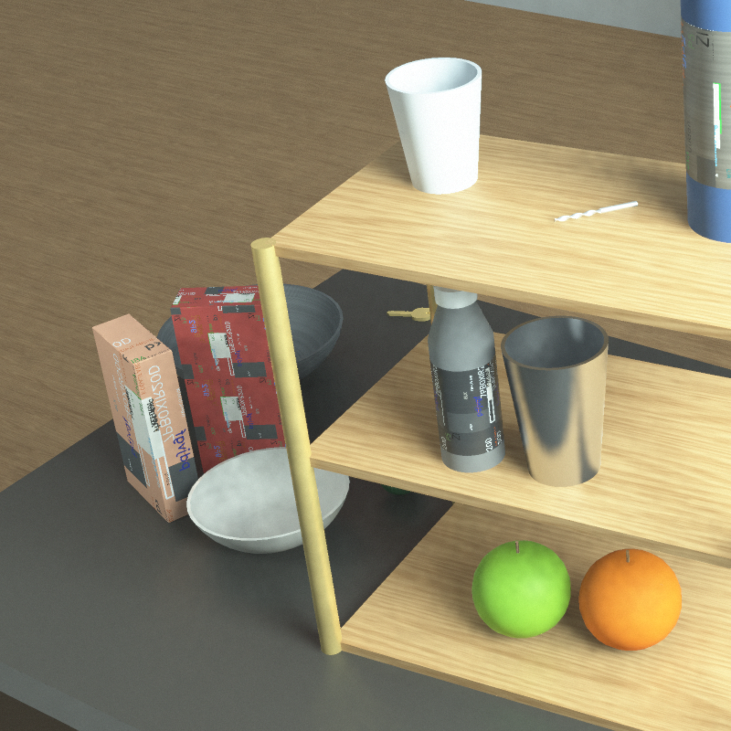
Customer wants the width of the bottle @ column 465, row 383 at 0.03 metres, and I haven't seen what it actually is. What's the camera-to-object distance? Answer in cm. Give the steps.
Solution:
Real size ≈ 4.6 cm
Edges: (432, 381), (497, 374)
Size in pixels = √((497 − 432)² + (381 − 374)²) = 65 px
Focal length ≈ 1790 px
Distance = focal length × real size ÷ size in pixels = 1790 × 4.6 ÷ 65 = 126.7 cm
